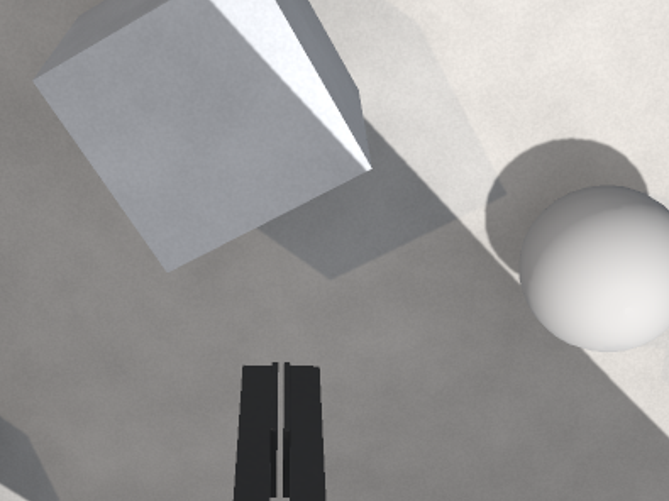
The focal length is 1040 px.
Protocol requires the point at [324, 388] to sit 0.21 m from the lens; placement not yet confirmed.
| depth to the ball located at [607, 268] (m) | 0.23 |
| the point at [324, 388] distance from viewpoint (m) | 0.29 |
